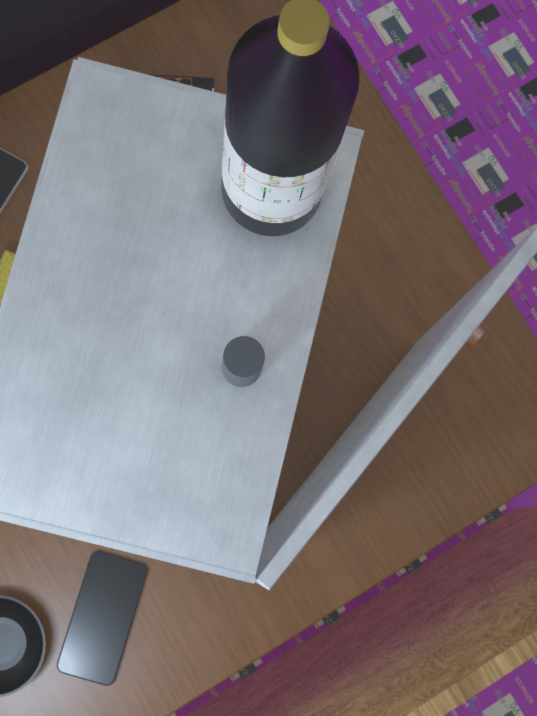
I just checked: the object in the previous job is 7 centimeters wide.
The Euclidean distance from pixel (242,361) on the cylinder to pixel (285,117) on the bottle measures 23 centimeters.
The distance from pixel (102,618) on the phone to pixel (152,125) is 73 centimeters.
